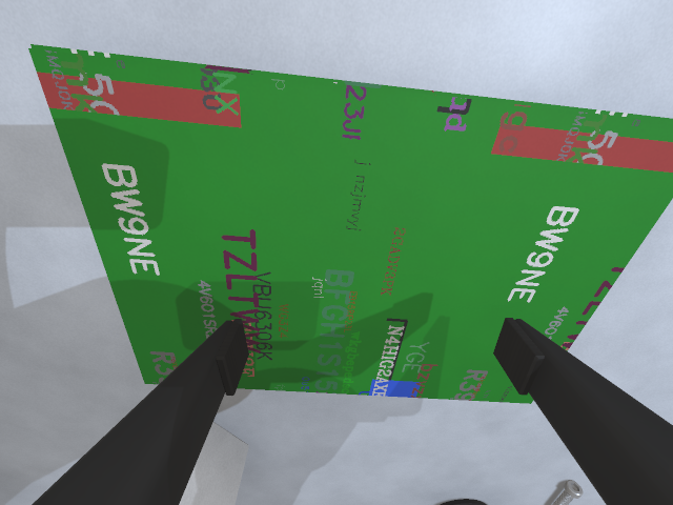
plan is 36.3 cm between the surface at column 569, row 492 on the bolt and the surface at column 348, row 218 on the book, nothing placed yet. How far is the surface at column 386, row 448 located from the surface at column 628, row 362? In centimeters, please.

14

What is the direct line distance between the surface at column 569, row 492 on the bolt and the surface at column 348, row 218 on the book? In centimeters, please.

26.1

